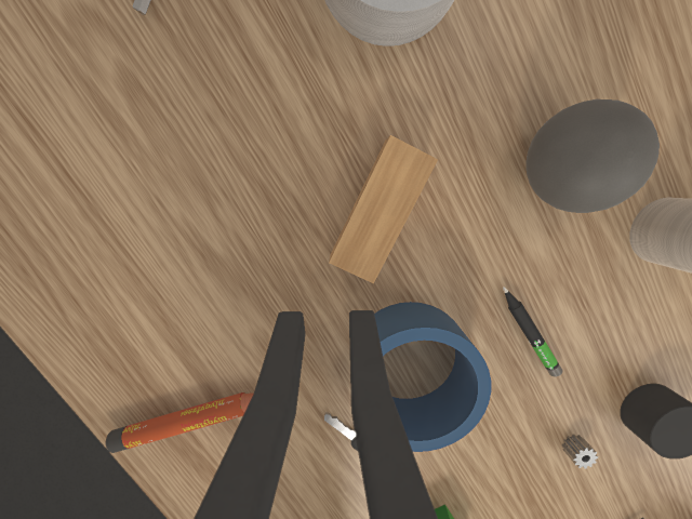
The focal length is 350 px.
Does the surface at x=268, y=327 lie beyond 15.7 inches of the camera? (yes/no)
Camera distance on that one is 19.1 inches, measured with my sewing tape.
Yes
